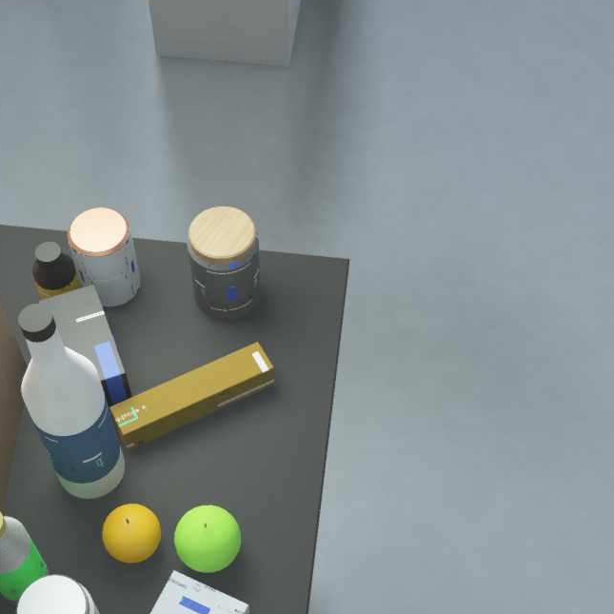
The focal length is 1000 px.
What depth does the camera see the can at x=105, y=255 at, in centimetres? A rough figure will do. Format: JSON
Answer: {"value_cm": 116}
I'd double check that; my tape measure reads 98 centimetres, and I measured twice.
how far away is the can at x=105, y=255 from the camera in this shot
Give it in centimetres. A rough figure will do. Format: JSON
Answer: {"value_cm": 98}
